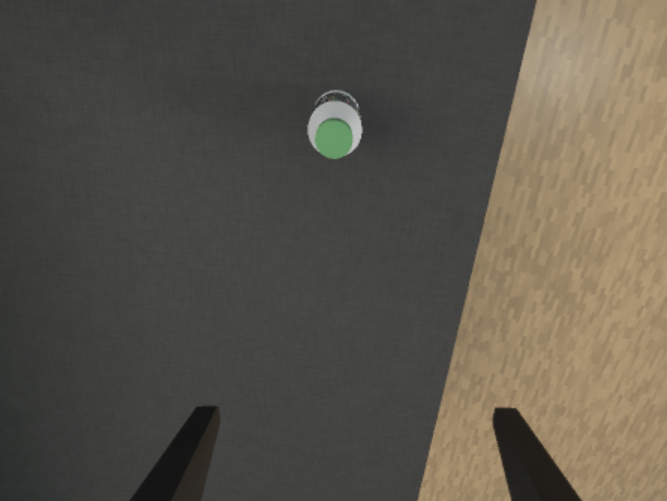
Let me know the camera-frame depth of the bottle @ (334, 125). 36.3 cm
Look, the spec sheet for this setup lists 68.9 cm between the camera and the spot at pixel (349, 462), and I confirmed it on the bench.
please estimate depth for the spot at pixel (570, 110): 121.3 cm
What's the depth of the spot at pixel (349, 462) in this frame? 68.9 cm
